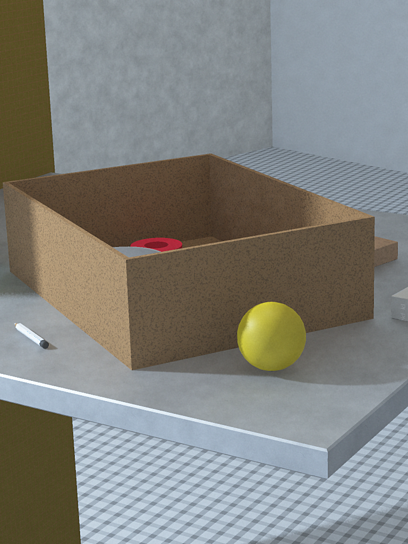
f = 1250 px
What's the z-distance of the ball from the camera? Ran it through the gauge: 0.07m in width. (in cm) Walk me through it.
Actual size = 7.0 cm, as given
Edges: (237, 336), (305, 336)
Size in the image = 305 - 237 = 68 px
Distance from the camera = focal length * actual size / size in the image = 1250 * 7.0 / 68 = 128.7 cm
